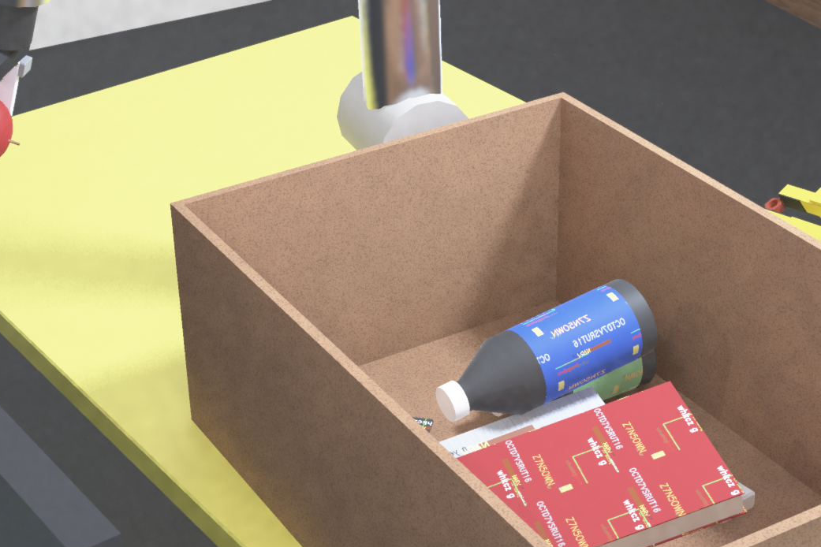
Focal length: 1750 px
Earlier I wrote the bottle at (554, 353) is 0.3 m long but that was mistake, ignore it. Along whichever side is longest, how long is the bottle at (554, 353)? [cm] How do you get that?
Distance ≈ 139.7 cm
Edges: (440, 407), (649, 307)
Size in pixels = sqrt((649 - 440)^2 + (407 - 307)^2) = 232 px
Actual size = distance * size in pixels / focal length = 139.7 * 232 / 1750 = 18.5 cm
